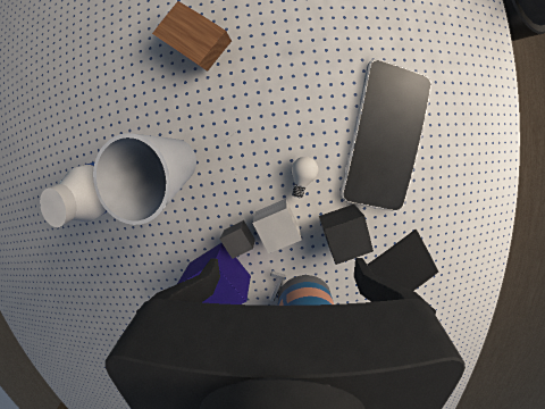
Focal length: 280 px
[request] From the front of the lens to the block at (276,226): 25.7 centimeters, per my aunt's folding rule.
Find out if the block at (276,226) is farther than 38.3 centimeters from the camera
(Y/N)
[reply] N
